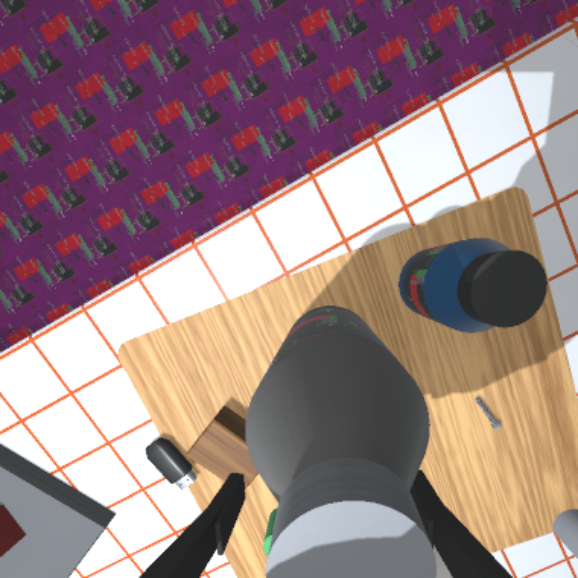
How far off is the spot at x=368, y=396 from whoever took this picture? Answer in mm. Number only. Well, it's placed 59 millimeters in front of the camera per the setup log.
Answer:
59
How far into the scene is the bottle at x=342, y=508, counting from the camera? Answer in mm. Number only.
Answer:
35
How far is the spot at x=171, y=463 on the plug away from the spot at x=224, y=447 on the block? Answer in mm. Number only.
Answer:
35
